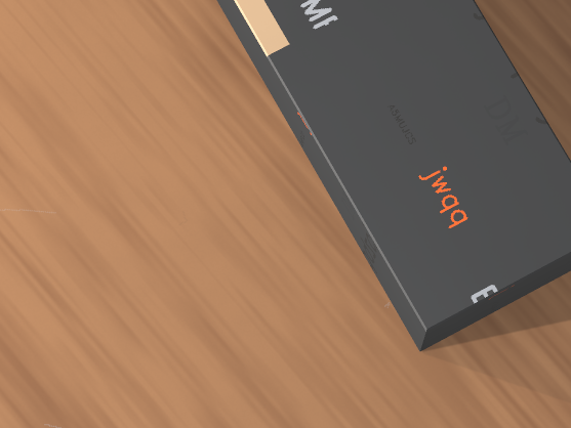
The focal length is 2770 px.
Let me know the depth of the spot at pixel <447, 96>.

119.8 cm

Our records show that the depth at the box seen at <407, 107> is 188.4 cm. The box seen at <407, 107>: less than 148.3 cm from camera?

No

